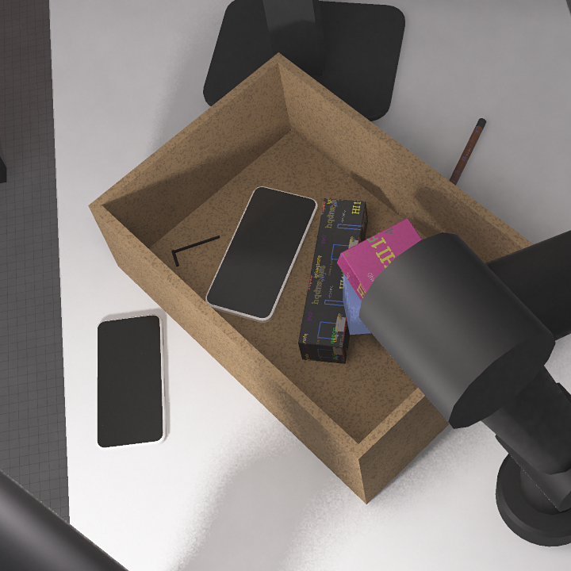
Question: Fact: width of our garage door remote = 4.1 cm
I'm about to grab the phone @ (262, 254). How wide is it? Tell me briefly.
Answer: In reality, the phone @ (262, 254) is 7.6 cm wide.

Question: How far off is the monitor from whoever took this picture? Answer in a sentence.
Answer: Seen from the camera, the monitor lies at a depth of 132.2 cm.

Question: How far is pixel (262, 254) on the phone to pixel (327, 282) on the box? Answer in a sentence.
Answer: The direct distance between pixel (262, 254) on the phone and pixel (327, 282) on the box works out to 9.7 cm.

